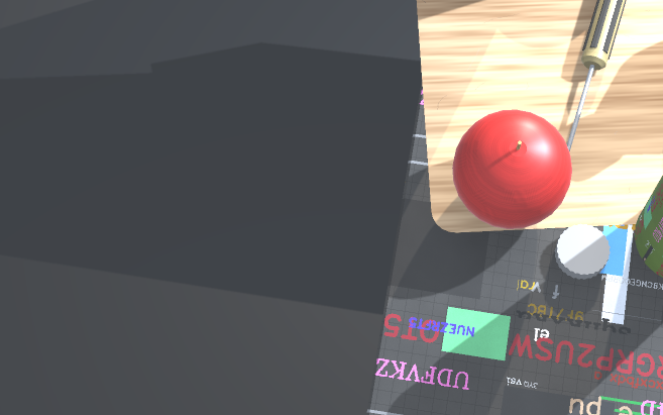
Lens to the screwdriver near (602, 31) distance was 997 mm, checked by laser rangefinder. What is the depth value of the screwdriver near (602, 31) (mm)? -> 997 millimetres
